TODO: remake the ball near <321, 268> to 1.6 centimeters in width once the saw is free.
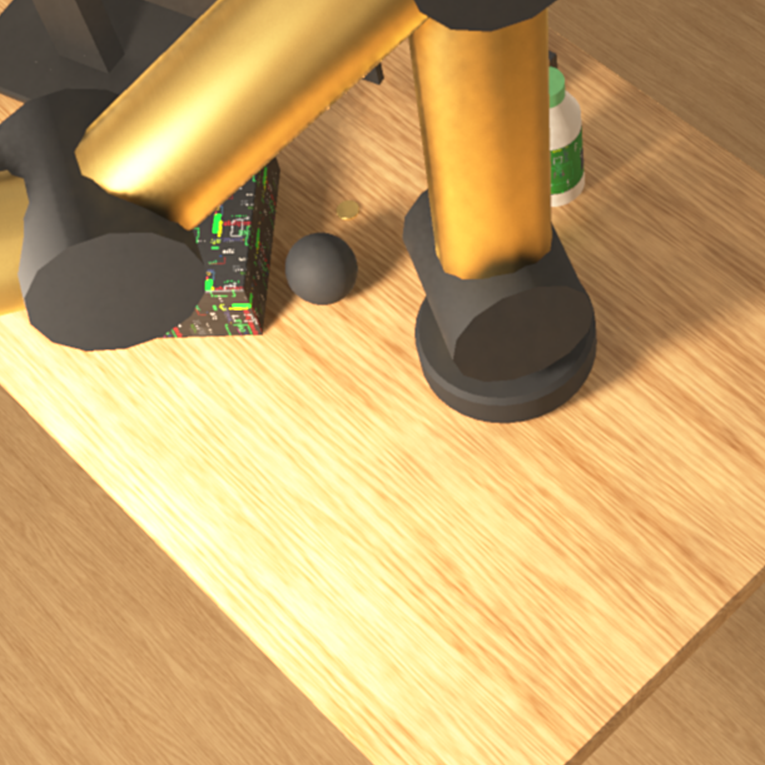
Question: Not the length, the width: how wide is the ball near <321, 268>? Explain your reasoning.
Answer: Depth ≈ 114.0 cm
Edge pixels: (286, 269), (357, 269)
Span in pixels = 357 − 286 = 71 px
Focal length ≈ 1480 px
Physical span = depth × span in pixels / focal length = 114.0 × 71 / 1480 = 5.5 cm
